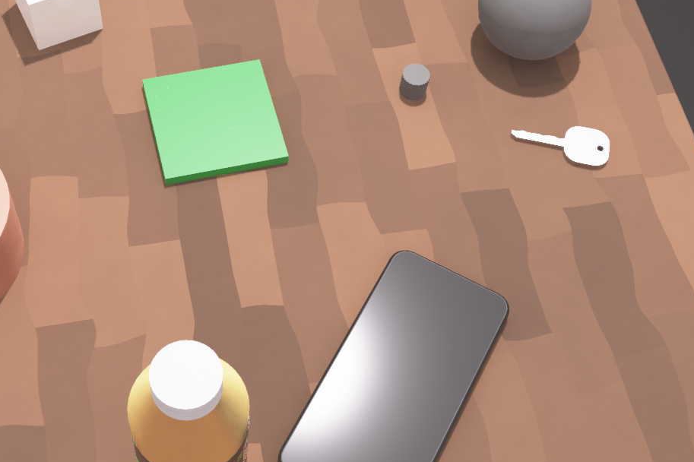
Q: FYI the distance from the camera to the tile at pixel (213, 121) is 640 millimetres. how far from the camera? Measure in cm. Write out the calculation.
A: Depth ≈ 64.0 cm (as stated)
No estimate is needed, so the answer is 64.0 cm.
